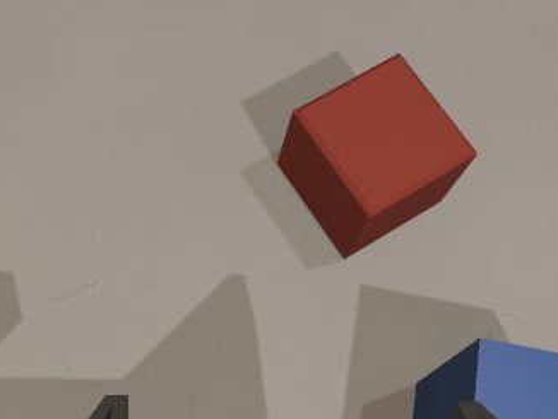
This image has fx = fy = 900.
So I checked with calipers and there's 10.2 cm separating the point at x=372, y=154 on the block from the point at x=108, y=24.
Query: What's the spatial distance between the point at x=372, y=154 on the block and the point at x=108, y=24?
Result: 10.2 cm
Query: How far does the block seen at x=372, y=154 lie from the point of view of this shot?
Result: 24.1 cm
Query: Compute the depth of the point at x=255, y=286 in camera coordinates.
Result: 26.1 cm
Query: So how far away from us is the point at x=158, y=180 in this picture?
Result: 26.9 cm
